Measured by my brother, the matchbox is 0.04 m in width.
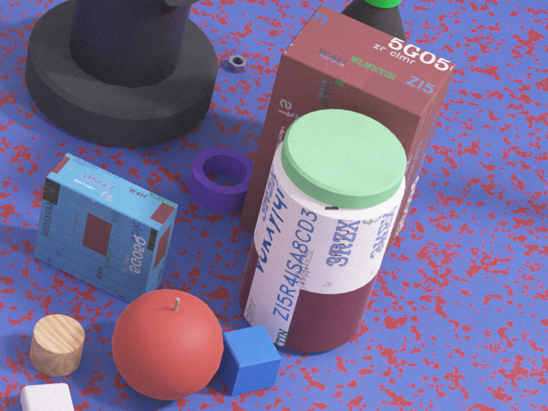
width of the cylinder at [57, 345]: 0.03 m
